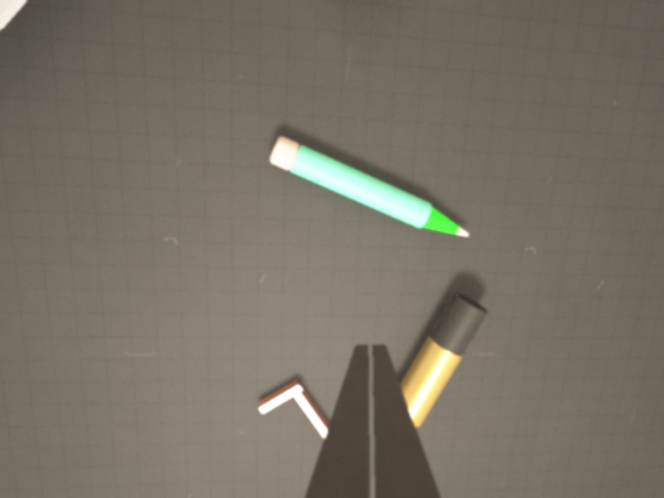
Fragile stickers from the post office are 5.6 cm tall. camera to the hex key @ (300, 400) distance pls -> Around 23 cm
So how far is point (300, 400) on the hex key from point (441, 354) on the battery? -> Around 7.1 cm
